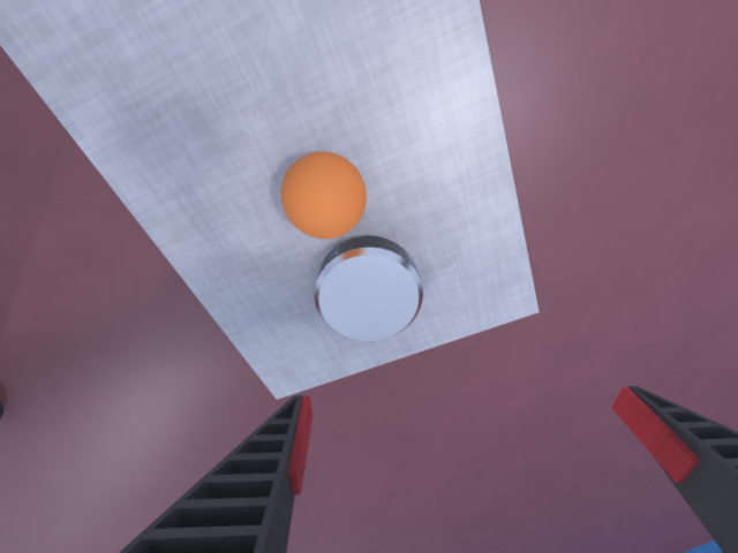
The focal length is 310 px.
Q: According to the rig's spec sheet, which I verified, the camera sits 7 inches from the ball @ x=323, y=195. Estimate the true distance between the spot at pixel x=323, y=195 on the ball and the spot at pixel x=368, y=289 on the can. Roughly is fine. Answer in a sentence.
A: It comes to 3 inches.
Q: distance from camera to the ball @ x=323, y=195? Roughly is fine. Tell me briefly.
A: From what you told me, 7 inches.
